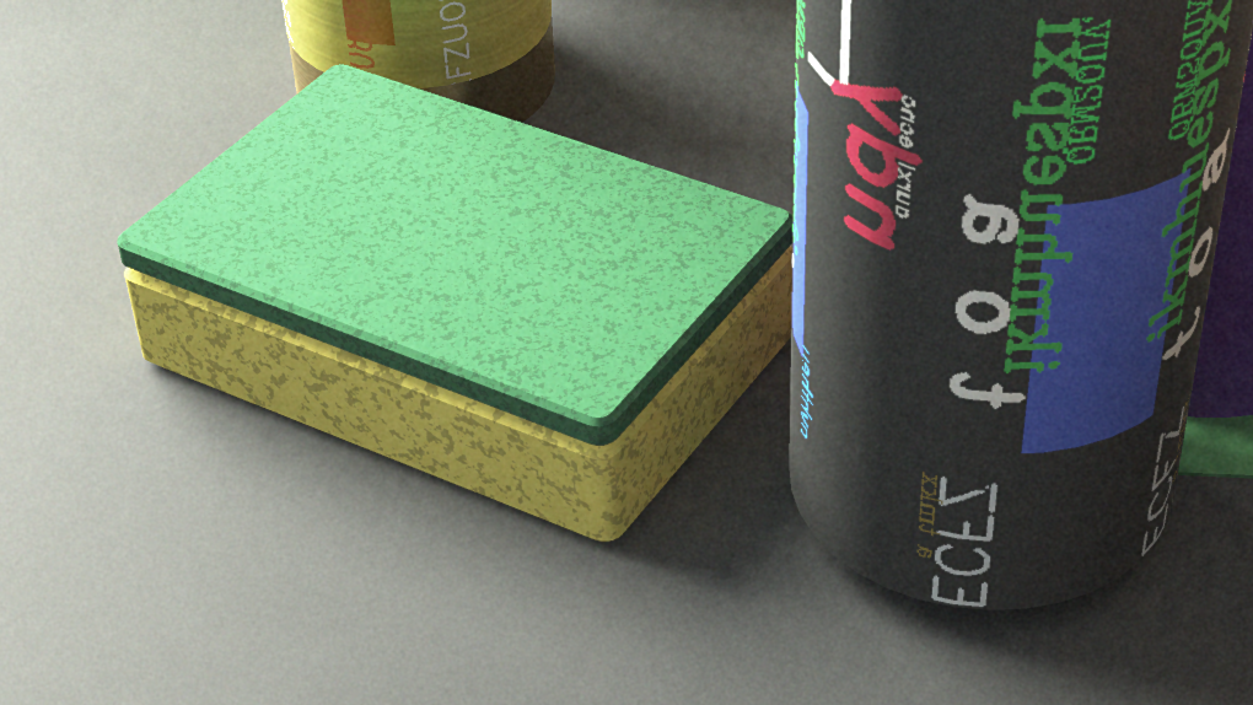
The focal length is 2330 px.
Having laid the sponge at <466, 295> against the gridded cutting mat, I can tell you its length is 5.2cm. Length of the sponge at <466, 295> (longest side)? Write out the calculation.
True size ~ 5.2 cm (from the question)
There's nothing to calculate: the length is 5.2 cm.
